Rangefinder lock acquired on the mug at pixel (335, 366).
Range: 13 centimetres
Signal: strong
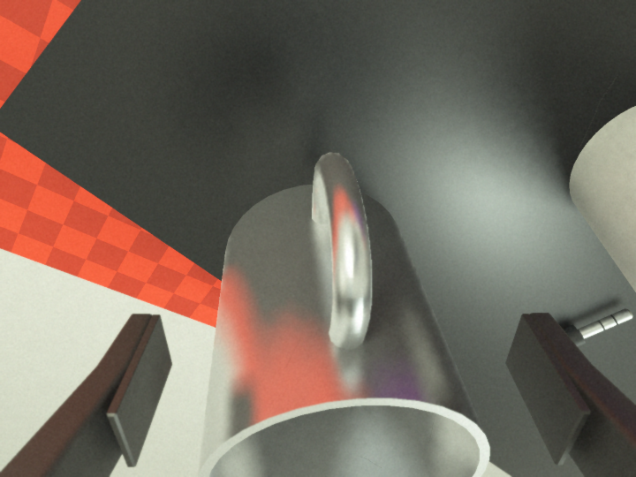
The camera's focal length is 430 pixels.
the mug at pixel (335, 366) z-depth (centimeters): 13
